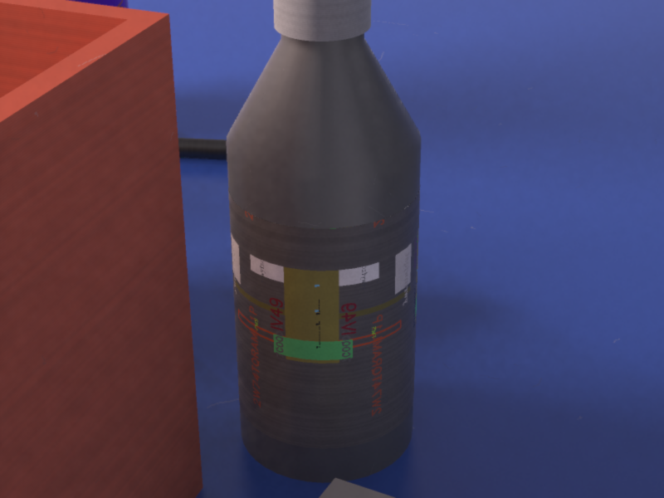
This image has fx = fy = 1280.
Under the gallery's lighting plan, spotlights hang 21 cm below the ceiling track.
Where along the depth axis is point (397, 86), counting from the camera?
76.2 cm
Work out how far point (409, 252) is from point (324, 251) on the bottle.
3.4 cm
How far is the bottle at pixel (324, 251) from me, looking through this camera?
39.8 cm
